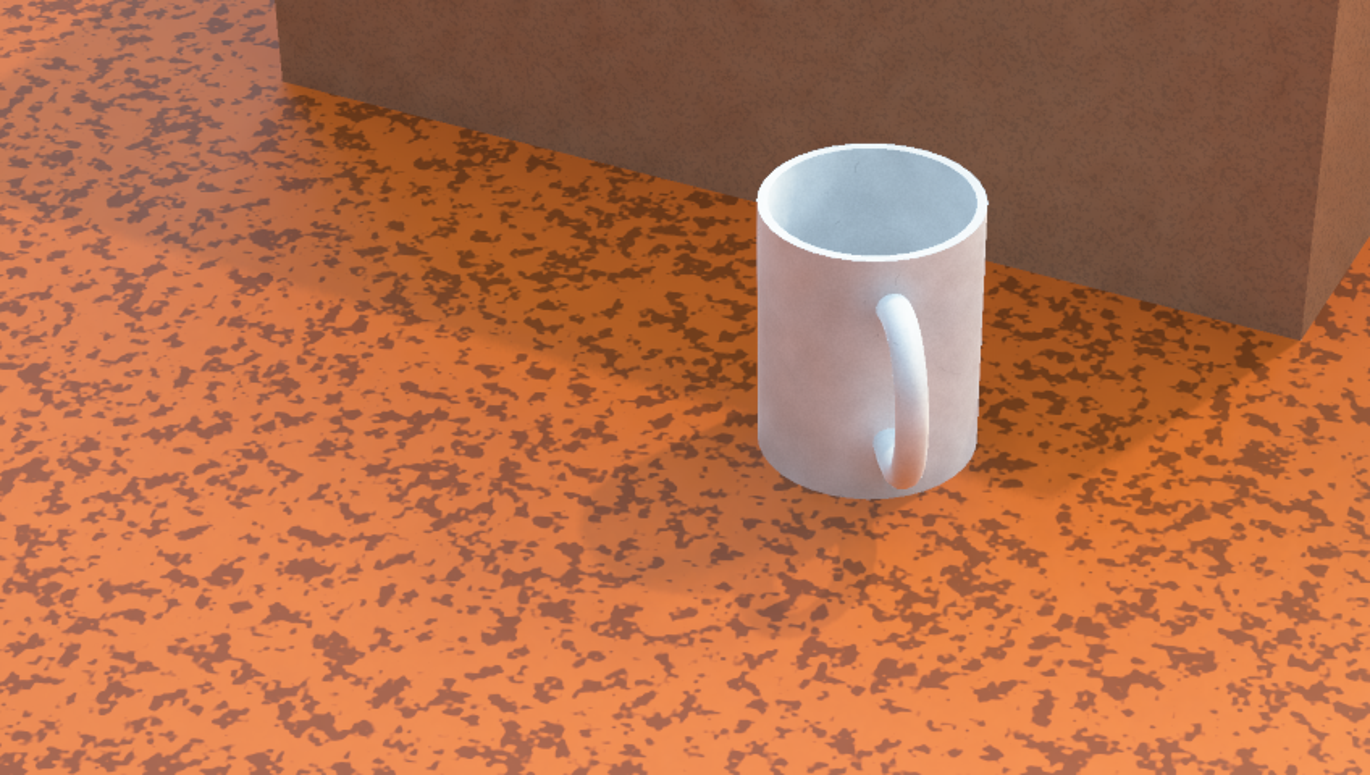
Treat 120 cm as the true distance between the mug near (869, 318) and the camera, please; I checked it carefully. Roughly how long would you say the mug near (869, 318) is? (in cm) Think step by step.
Distance ≈ 120.0 cm (your figure)
Opposite edges: (872, 144), (872, 498)
Size in the image = 498 - 144 = 354 px
Focal length ≈ 3200 px
Actual size = distance × size in the image / focal length = 120.0 × 354 / 3200 = 13.3 cm
